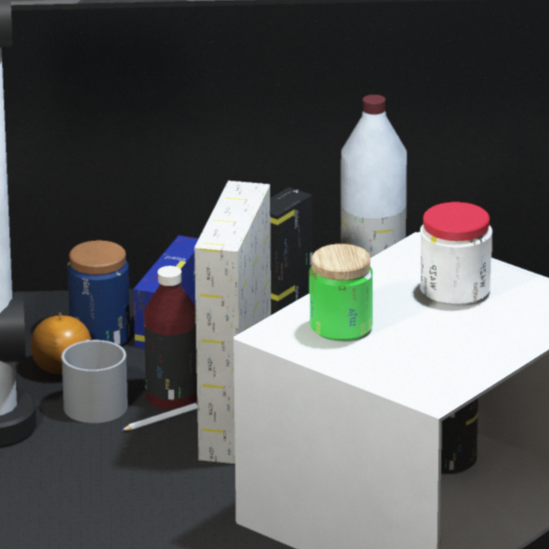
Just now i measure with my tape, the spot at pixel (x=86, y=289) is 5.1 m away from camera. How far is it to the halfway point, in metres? 2.55 m.
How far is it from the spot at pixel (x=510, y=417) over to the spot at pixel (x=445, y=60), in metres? 0.8 m.
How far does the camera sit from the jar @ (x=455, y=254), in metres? 4.66 m.
